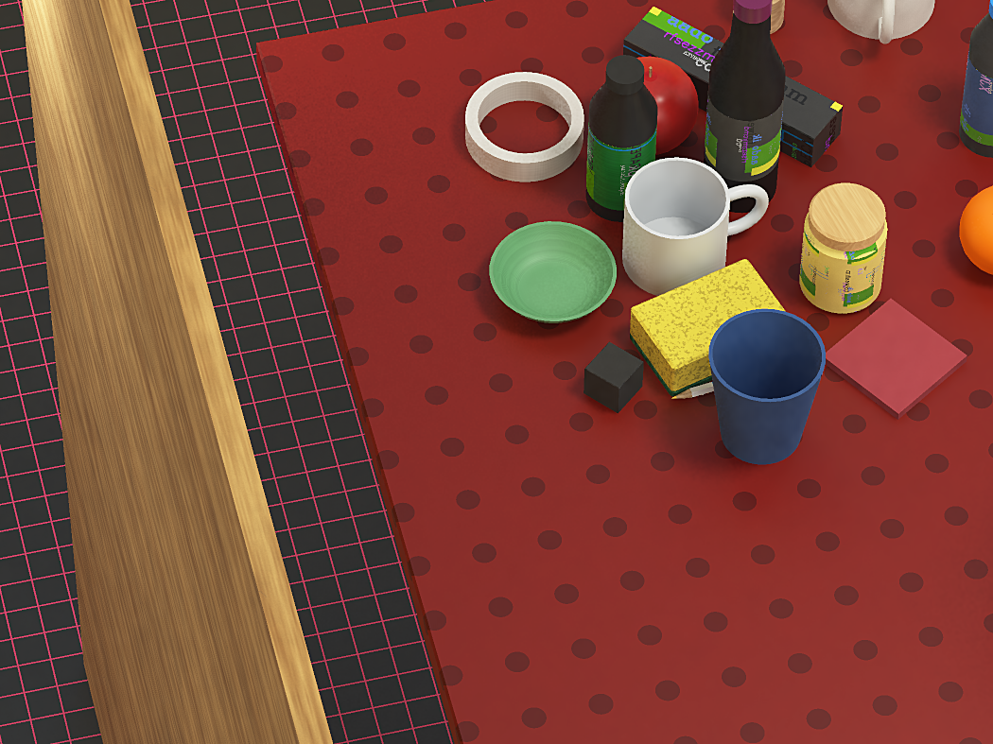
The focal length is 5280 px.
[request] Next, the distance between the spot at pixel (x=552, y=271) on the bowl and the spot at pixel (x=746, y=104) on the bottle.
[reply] 21 cm
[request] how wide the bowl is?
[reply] 10 cm
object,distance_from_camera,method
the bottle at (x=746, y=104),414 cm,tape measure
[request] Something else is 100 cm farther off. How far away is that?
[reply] 514 cm
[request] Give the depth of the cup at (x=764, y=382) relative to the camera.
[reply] 412 cm
